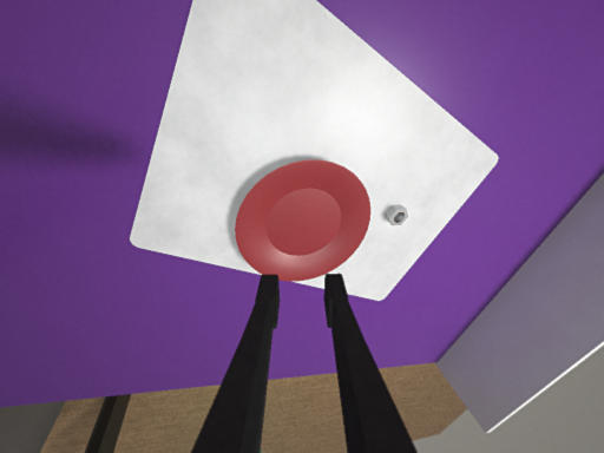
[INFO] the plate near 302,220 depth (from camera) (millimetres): 386
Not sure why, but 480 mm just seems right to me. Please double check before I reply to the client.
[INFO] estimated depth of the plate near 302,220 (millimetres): 386
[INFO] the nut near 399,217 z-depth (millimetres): 431
